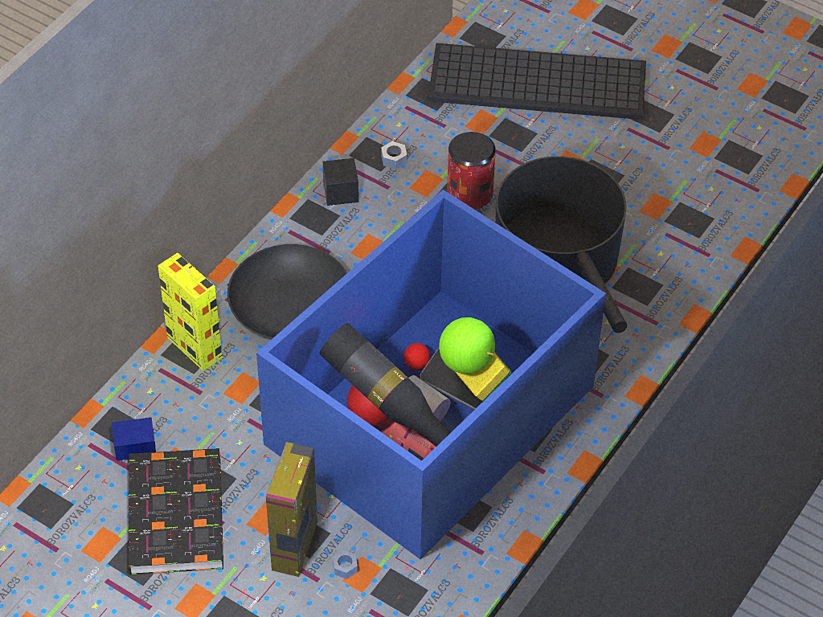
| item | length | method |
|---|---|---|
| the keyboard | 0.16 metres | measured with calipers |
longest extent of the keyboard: 0.16 metres
